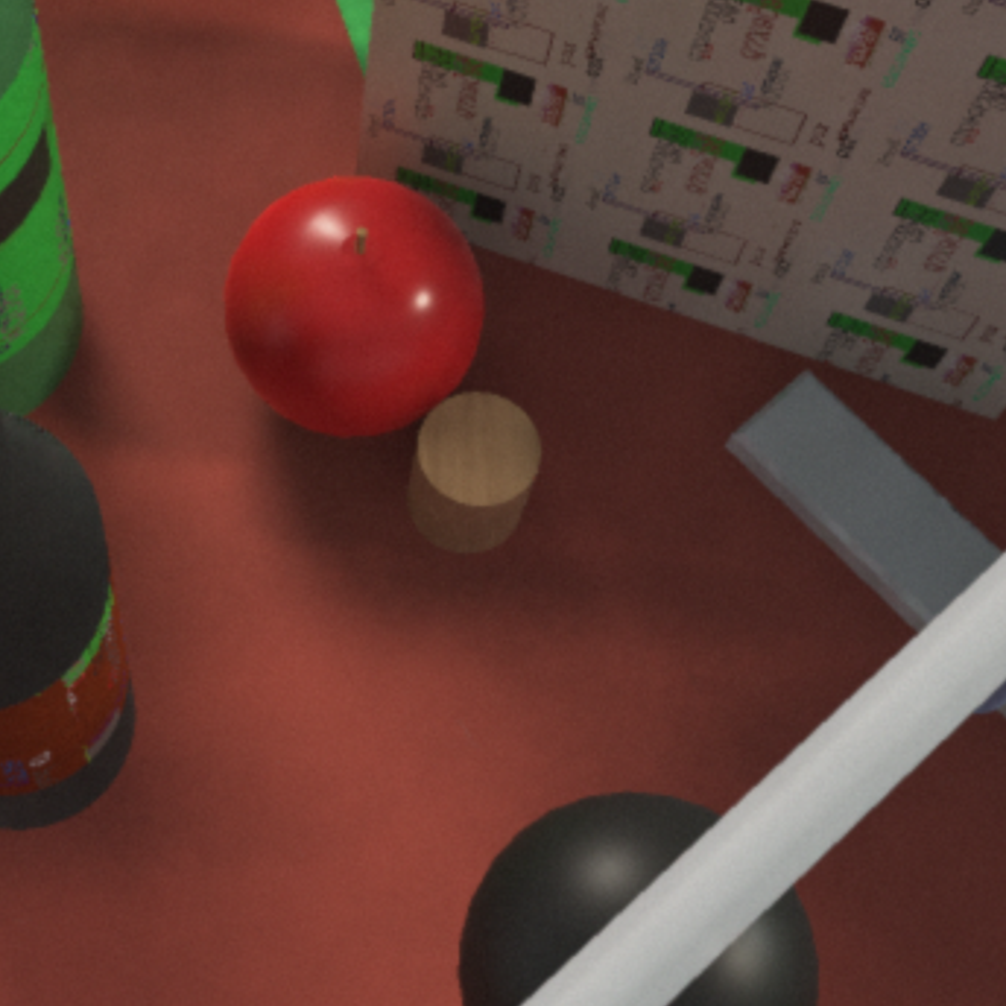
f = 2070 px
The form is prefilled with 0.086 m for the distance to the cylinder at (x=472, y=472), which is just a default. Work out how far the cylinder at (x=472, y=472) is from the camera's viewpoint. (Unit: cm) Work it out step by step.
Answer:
True size ≈ 3.0 cm
Edges: (416, 454), (527, 491)
Size in pixels = √((527 − 416)² + (491 − 454)²) = 117 px
Distance = focal length × true size / size in pixels = 2070 × 3.0 / 117 = 53.1 cm
